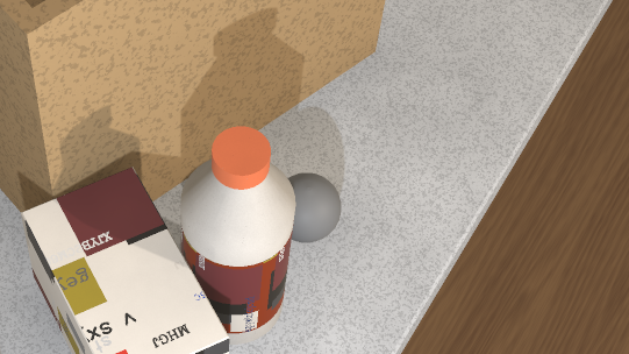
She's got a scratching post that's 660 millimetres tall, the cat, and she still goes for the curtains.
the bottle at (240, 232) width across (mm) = 59
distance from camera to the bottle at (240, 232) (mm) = 716
